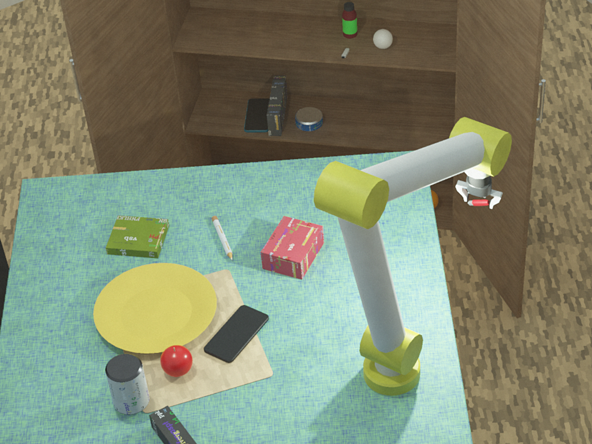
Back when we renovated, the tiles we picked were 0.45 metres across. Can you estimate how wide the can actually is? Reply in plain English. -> I'd say 0.07 metres.
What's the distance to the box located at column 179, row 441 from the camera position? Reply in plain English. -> About 2.7 metres.
